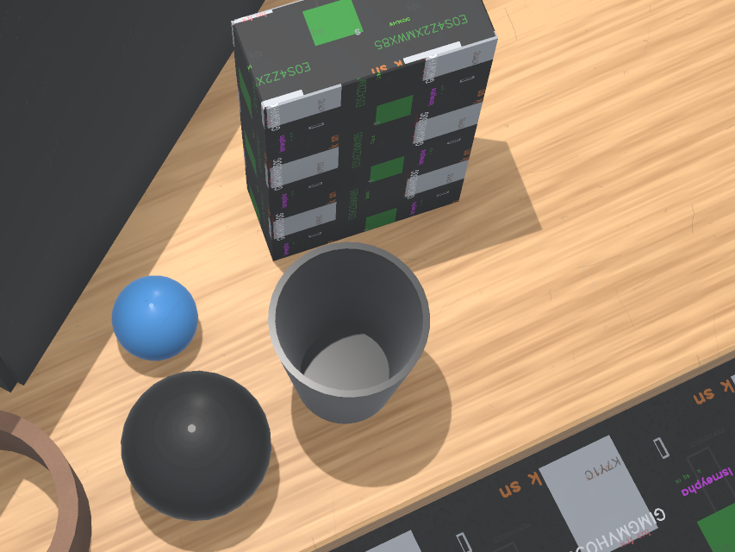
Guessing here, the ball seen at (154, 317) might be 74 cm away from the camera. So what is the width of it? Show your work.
Distance from the camera ≈ 76.4 cm
Edge pixels: (112, 317), (197, 317)
Size in the image = 197 − 112 = 85 px
Focal length ≈ 1660 px
True size = distance from the camera × size in the image ÷ focal length = 76.4 × 85 ÷ 1660 = 3.9 cm
